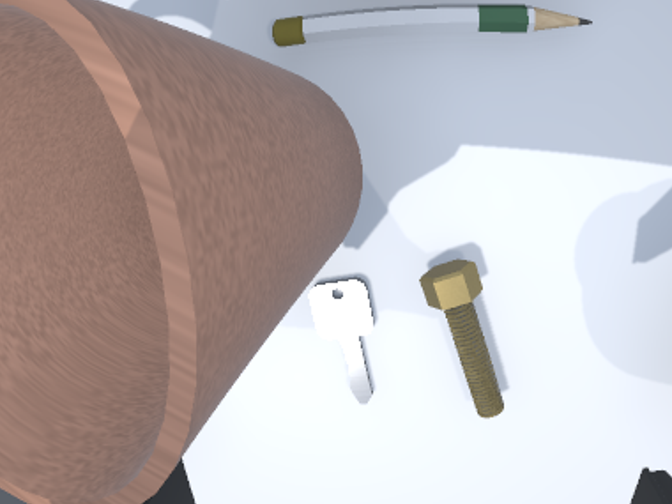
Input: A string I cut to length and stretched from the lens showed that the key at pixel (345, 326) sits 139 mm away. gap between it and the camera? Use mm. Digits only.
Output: 139
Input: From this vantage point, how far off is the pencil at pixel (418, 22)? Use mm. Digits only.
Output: 111
